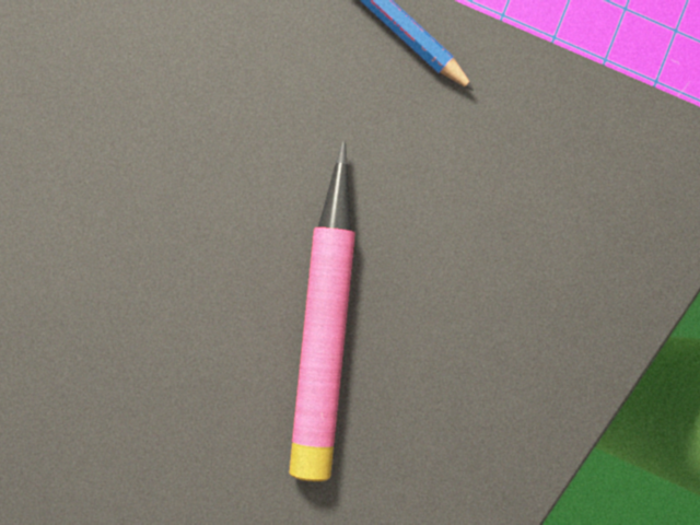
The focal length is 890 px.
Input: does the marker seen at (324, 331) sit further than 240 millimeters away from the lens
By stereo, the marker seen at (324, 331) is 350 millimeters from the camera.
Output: yes
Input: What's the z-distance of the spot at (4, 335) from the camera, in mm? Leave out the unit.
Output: 355
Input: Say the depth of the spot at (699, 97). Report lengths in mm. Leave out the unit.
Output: 384
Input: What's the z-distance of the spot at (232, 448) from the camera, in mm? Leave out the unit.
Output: 361
